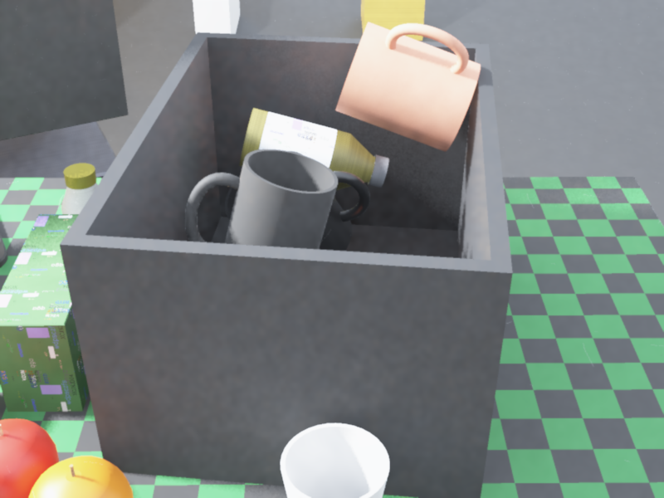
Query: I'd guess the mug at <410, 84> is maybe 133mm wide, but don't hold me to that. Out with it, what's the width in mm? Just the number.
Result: 111
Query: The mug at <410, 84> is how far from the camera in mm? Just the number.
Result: 808
